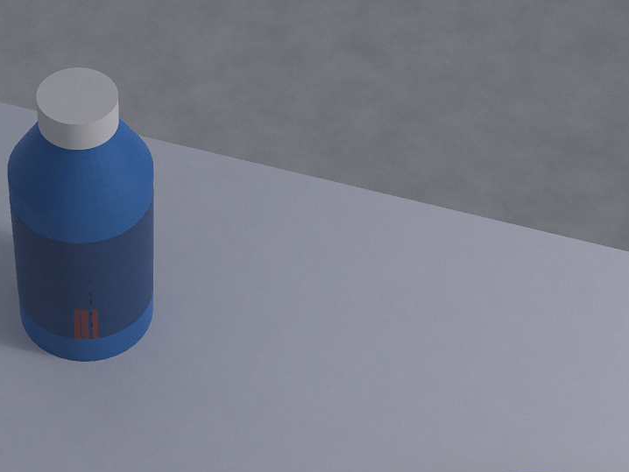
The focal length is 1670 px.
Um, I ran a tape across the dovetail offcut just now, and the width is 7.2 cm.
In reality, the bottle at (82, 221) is 5.4 cm wide.
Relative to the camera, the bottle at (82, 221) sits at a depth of 62 cm.
